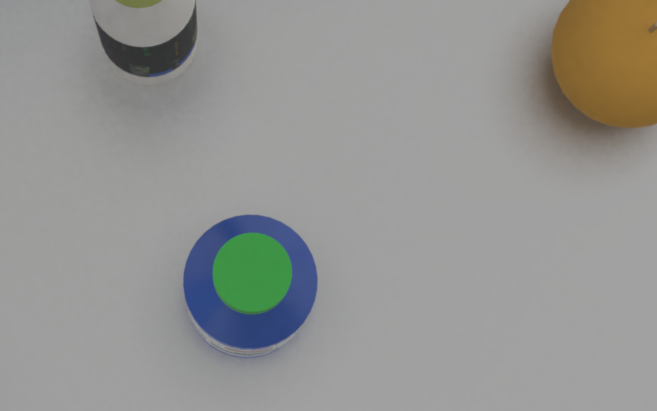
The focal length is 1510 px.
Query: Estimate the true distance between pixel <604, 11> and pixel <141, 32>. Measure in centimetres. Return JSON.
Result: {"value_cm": 19.8}
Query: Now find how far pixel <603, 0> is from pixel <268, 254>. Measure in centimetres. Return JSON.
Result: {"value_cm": 19.4}
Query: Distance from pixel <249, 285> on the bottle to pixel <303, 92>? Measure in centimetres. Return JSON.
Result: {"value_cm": 15}
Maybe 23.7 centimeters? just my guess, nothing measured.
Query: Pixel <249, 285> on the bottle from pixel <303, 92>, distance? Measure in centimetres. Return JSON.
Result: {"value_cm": 15}
